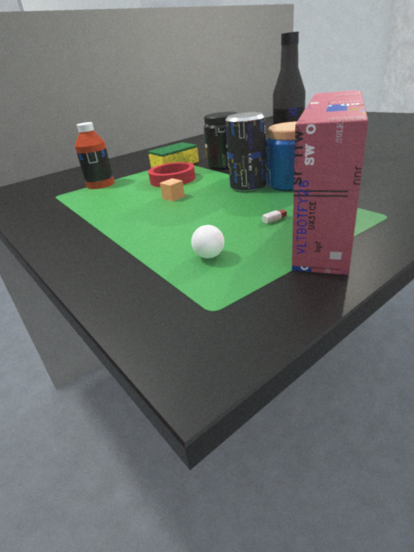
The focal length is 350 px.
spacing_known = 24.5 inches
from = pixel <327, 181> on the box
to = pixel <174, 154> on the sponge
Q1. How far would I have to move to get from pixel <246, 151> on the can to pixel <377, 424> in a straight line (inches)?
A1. 37.3

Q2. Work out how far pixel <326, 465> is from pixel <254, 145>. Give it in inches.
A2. 35.7

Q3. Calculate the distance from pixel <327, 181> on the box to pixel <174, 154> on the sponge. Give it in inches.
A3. 24.5

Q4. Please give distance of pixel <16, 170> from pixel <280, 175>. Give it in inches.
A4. 30.8

